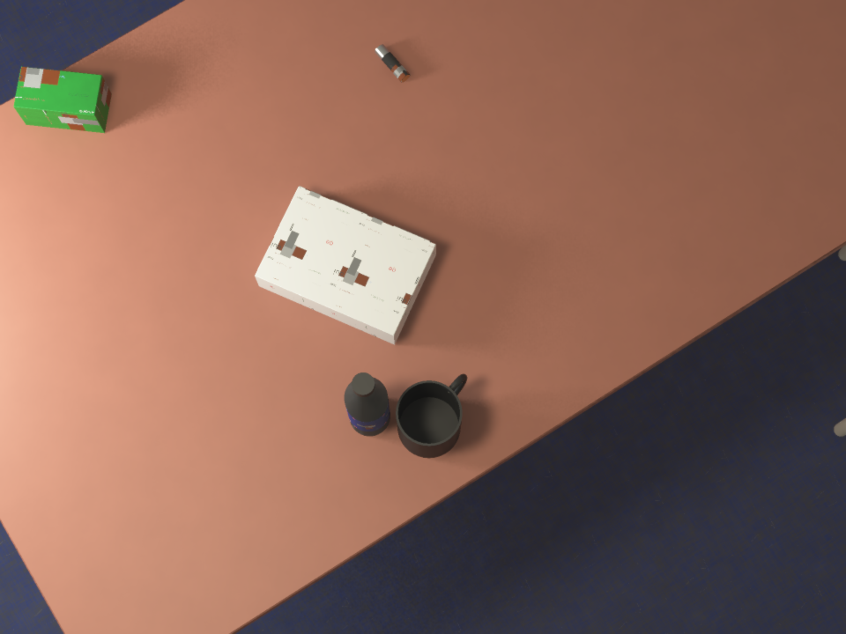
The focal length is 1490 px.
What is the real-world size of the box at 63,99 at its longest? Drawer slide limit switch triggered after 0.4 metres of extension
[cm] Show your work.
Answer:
Distance ≈ 224.2 cm
Edge pixels: (16, 94), (109, 104)
Span in the image = √((109 - 16)² + (104 - 94)²) = 94 px
Real span = distance · span in the image / focal length = 224.2 · 94 / 1490 = 14.1 cm
